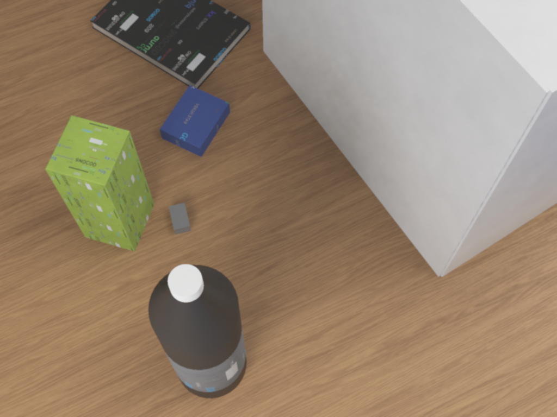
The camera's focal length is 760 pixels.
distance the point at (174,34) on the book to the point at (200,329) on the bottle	58 cm
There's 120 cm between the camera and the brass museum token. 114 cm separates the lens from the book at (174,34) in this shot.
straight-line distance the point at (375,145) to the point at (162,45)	38 cm
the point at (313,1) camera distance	90 cm
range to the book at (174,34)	114 cm
